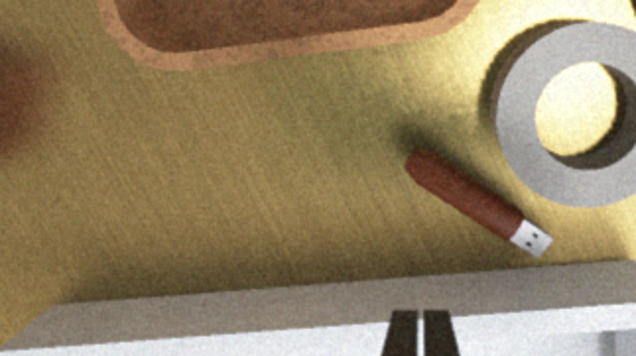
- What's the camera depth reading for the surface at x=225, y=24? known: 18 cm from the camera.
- 18 cm
